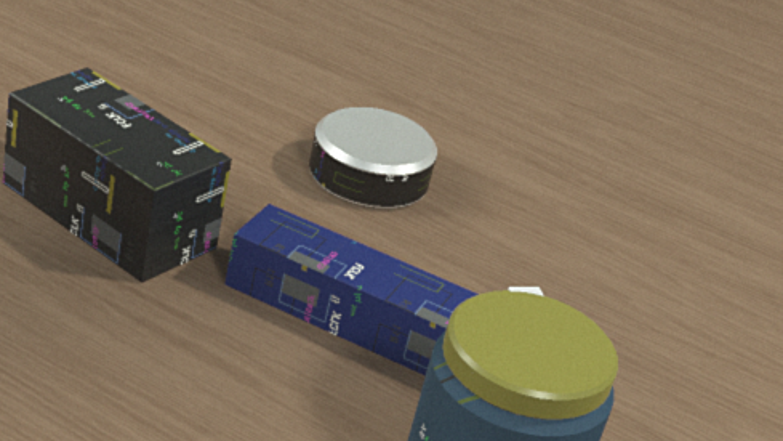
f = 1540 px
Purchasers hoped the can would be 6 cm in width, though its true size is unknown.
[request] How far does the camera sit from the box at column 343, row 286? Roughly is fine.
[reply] 90 cm
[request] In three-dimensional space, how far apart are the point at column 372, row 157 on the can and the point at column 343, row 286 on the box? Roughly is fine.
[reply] 16 cm
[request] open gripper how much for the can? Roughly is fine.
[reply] 8 cm
